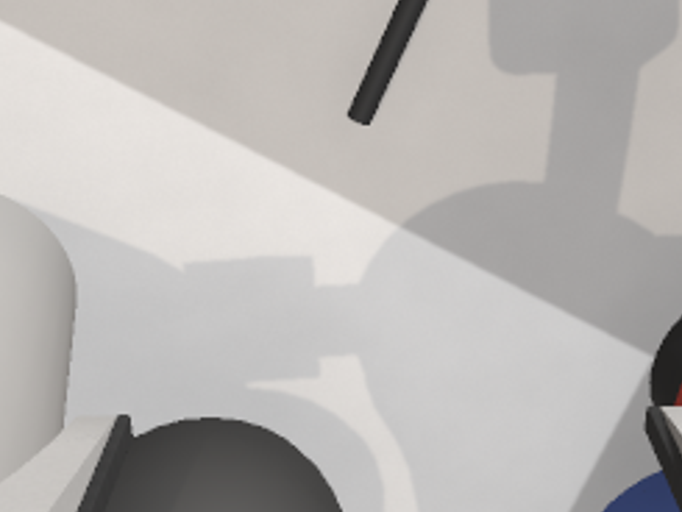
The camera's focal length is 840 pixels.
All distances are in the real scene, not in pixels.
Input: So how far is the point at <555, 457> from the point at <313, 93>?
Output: Roughly 5.3 in.
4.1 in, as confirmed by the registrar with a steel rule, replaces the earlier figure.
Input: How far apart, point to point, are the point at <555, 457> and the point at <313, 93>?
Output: 4.1 in.
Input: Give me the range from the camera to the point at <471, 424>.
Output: Roughly 7.5 in.
